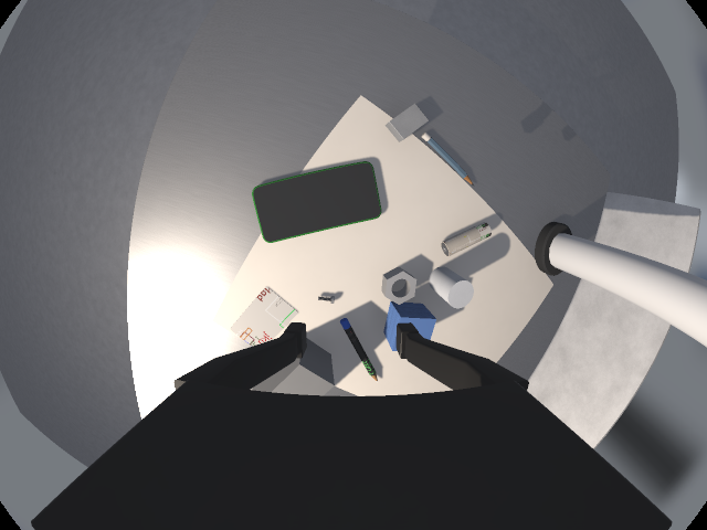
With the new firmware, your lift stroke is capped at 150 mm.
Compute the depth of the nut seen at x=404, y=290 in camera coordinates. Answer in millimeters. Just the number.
333
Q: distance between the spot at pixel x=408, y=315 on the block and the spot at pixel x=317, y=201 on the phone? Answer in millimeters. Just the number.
170
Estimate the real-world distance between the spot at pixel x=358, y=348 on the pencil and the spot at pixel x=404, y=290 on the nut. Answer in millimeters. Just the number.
101
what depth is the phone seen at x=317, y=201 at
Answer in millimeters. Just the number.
290
